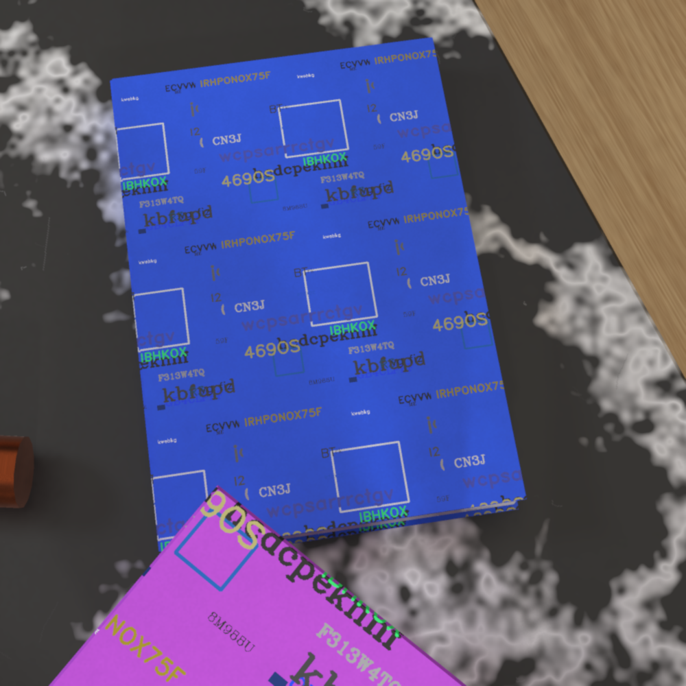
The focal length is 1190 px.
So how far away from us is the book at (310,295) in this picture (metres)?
0.459 m.
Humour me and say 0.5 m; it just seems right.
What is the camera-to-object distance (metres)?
0.459 m.
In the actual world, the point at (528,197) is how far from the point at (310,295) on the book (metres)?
0.106 m.
